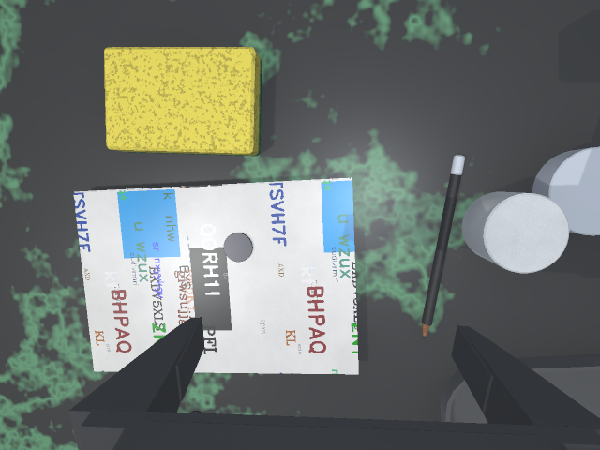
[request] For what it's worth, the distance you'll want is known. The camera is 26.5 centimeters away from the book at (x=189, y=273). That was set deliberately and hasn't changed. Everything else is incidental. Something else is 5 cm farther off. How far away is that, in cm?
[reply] 31.5
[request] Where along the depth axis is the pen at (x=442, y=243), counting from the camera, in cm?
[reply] 25.2
